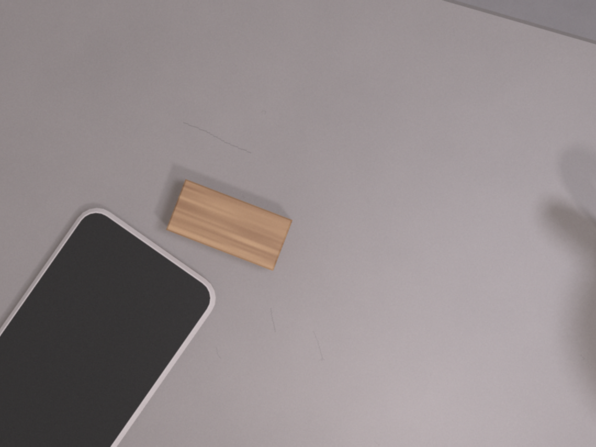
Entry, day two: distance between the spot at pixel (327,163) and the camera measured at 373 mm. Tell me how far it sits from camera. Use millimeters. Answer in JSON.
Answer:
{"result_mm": 373}
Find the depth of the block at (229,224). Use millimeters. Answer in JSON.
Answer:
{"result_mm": 357}
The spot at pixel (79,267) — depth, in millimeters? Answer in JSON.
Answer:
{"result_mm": 366}
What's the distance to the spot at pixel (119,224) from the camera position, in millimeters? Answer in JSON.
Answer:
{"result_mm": 366}
